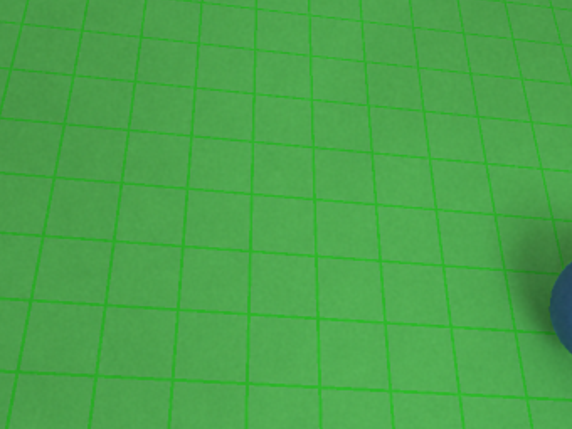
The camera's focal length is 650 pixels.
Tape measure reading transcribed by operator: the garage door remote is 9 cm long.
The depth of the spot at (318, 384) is 20 cm.
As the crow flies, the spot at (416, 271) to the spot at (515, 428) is 6 cm.
